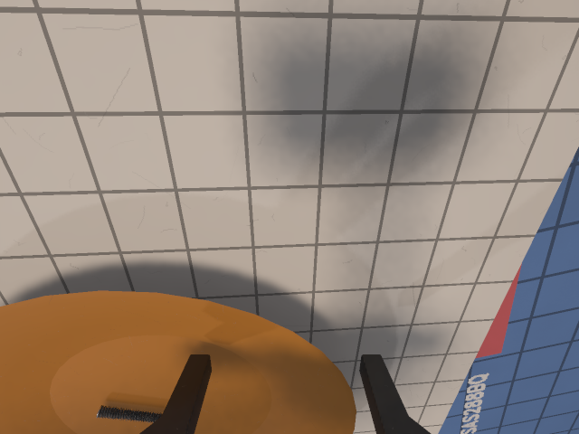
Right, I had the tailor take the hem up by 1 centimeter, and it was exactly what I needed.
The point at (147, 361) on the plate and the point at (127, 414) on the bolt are 4 centimeters apart.
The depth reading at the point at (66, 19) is 8 centimeters.
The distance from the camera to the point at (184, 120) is 9 centimeters.
